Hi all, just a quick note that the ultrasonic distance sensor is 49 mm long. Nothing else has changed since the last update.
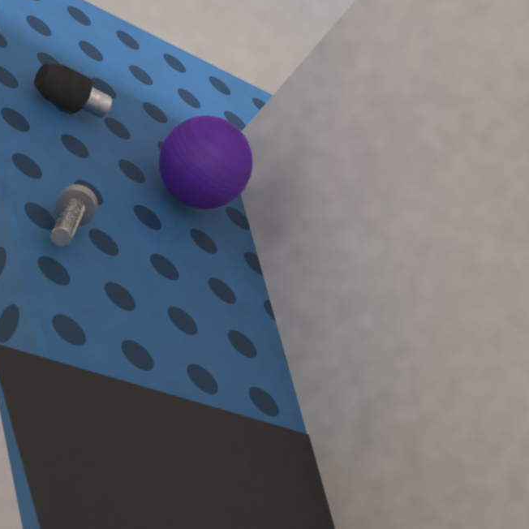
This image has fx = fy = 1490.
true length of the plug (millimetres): 36
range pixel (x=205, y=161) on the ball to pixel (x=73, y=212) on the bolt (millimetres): 86
